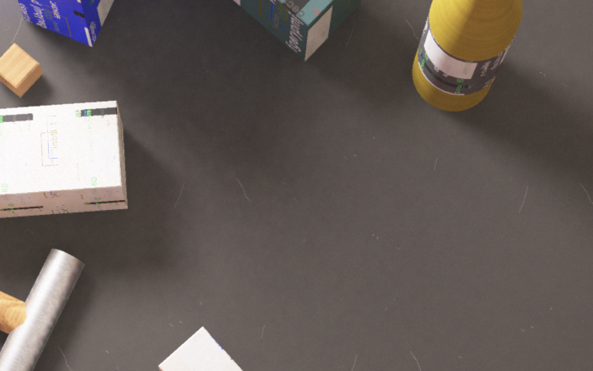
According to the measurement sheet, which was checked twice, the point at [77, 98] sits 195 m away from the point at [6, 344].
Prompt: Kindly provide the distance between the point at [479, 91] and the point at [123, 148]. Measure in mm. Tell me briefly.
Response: Just about 263 millimetres.

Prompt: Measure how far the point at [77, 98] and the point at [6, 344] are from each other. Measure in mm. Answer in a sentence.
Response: Roughly 195 millimetres. The 195 m figure must have the wrong number or unit.

